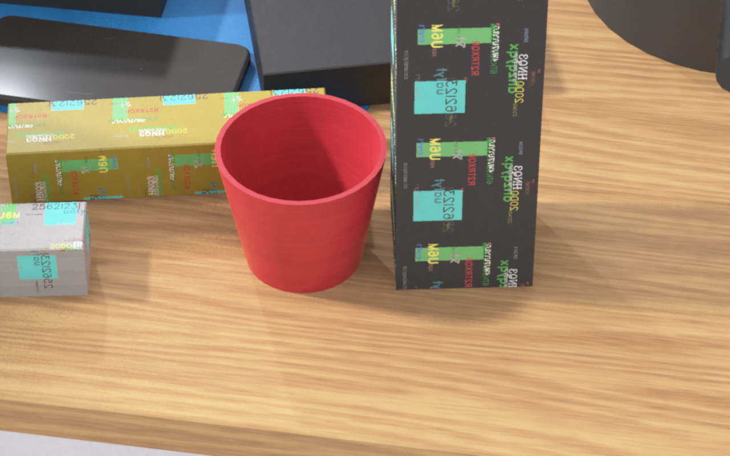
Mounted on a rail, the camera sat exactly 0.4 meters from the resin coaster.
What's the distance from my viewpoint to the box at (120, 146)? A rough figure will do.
1.4 meters.
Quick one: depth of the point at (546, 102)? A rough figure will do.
1.5 meters.
